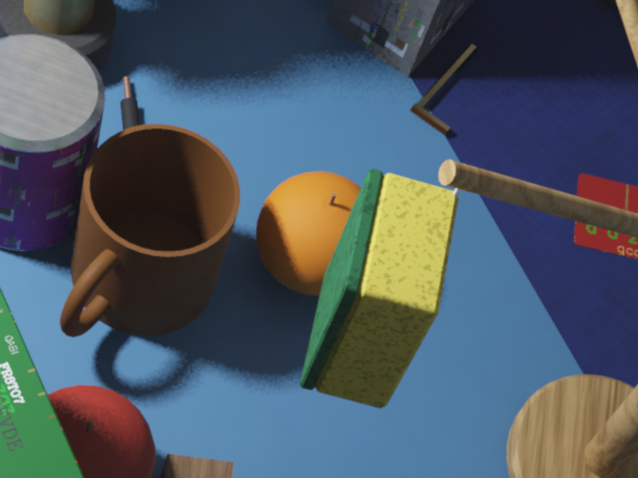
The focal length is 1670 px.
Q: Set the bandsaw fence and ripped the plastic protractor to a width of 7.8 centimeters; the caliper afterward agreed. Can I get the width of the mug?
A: Approx. 7.9 centimeters.
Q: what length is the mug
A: Approx. 11.9 centimeters.
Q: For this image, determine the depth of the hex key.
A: Approx. 106.1 centimeters.
